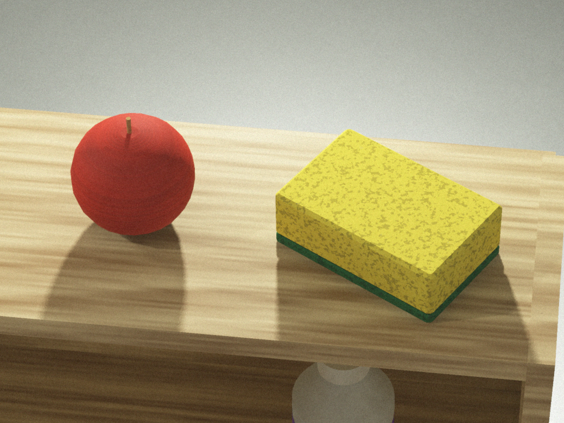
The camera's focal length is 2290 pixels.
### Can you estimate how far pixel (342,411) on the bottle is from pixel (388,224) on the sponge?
0.14 metres.

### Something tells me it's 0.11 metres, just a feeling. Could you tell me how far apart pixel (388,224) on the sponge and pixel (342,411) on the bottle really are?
0.14 metres.

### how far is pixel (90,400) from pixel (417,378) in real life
0.21 metres.

